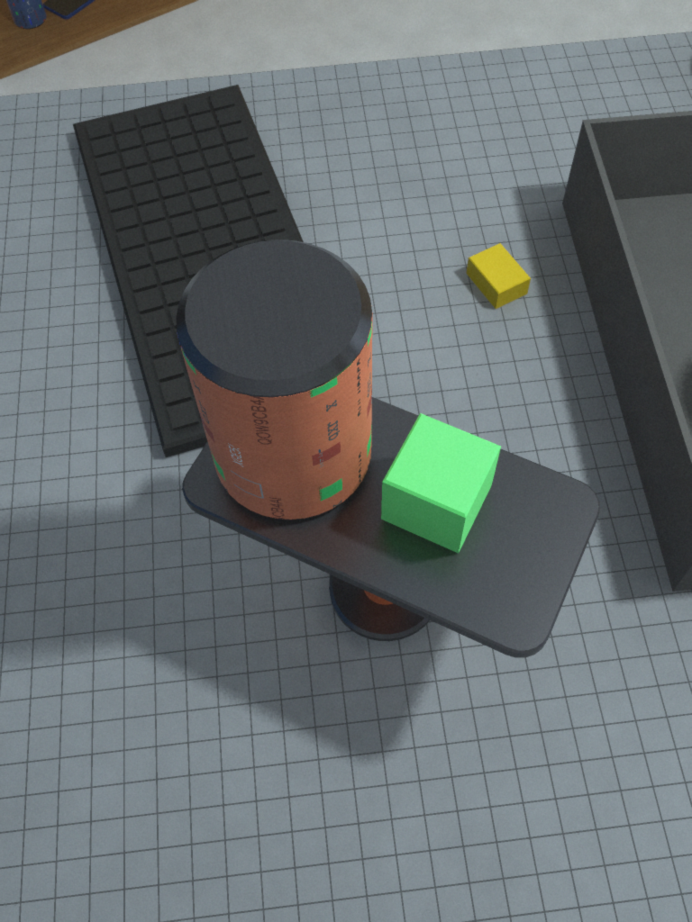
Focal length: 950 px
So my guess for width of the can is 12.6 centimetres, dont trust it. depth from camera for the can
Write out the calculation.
Real size: about 7.1 cm
Edges: (190, 379), (371, 379)
Apparent size = 371 - 190 = 181 px
Distance = focal length * real size / apparent size = 950 * 7.1 / 181 = 37.3 cm
